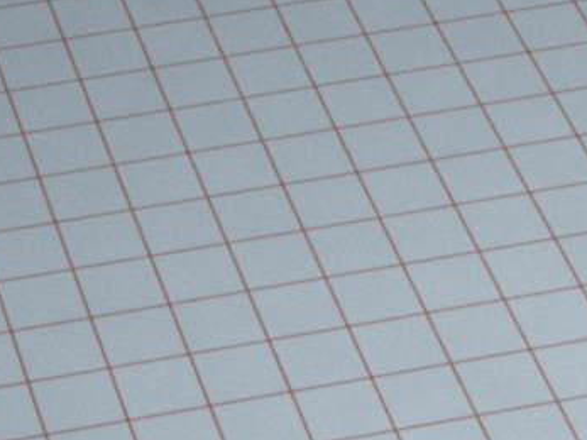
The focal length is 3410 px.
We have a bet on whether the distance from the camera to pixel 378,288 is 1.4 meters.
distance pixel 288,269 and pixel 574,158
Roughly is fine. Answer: Approx. 0.2 meters.
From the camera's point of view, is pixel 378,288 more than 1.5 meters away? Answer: Yes.
